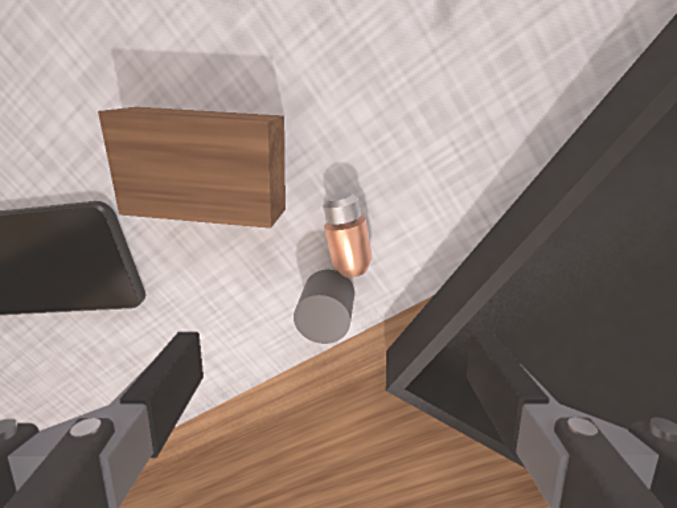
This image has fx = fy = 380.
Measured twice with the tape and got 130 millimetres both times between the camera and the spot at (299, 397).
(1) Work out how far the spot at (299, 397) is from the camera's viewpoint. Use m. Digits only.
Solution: 0.13
